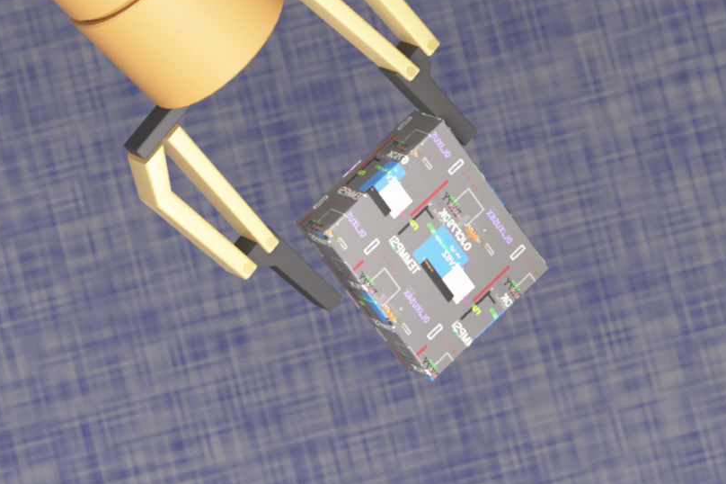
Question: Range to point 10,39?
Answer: I'd say 2.01 meters.

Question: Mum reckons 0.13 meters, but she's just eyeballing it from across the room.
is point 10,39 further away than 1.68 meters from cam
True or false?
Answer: True.

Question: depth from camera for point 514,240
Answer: It's about 1.7 meters away.

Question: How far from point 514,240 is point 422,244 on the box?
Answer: Around 0.05 meters, point to point.

